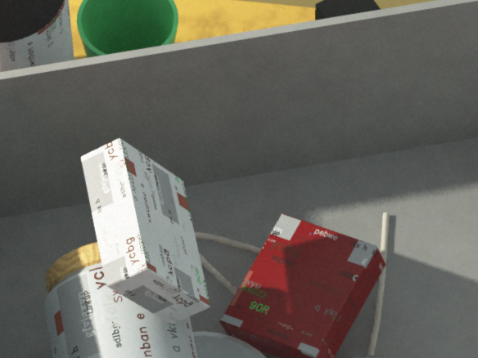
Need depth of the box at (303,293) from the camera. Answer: 1.8 metres.
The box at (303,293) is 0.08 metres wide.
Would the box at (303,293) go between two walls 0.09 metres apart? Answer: yep
